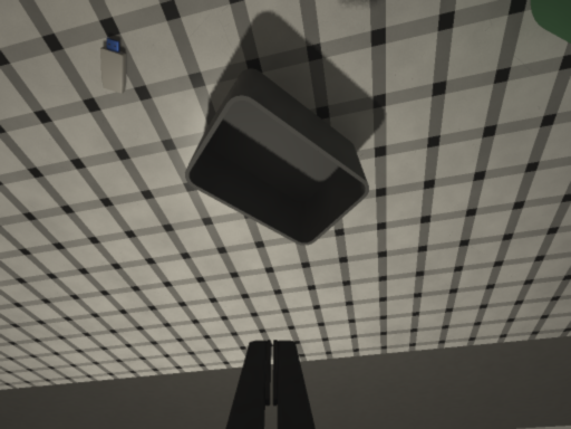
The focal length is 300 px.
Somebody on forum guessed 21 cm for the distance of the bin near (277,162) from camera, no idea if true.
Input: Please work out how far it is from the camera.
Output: 26.3 cm.
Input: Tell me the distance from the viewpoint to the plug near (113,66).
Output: 21.1 cm.
